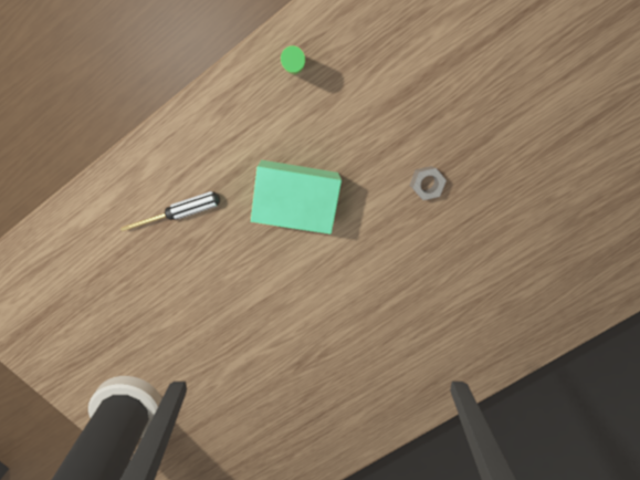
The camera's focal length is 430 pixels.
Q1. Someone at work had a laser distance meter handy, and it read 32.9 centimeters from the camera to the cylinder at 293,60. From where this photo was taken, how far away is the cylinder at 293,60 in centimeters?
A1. The distance between the lens and the cylinder at 293,60 is 32.9 centimeters.

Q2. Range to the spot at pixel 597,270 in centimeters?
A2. Measured from the camera, the spot at pixel 597,270 is 45.1 centimeters away.

